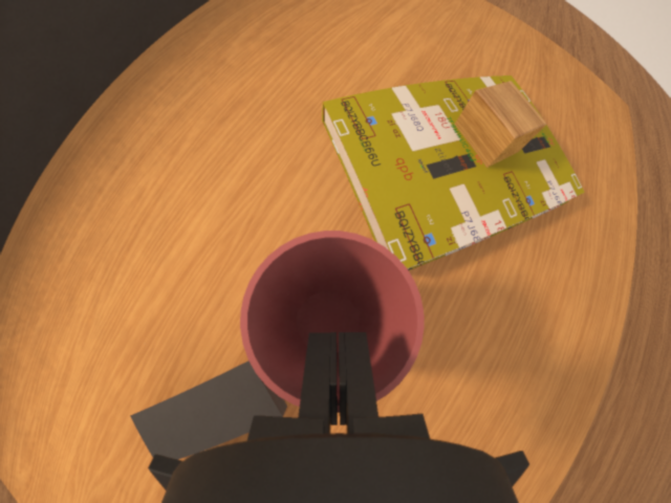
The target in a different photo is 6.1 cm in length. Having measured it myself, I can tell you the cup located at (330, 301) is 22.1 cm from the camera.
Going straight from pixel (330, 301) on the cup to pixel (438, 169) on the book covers 13.4 cm.
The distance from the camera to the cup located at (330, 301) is 22.1 cm.
